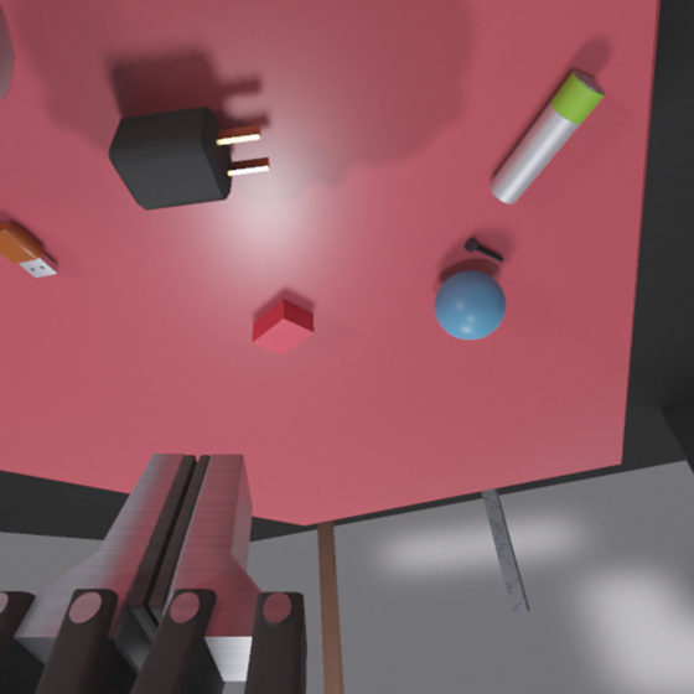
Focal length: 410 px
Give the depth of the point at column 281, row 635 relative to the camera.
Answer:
6.6 centimeters
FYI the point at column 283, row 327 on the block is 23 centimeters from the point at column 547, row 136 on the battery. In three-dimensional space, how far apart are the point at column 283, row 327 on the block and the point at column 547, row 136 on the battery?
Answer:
23 centimeters
